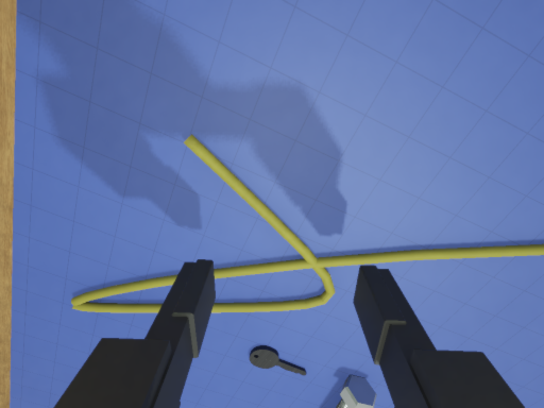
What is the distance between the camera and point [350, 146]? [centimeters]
The depth is 15.1 centimeters.
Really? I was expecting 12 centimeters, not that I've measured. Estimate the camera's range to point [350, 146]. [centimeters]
About 15.1 centimeters from the camera.
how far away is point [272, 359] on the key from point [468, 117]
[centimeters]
It comes to 21.9 centimeters.
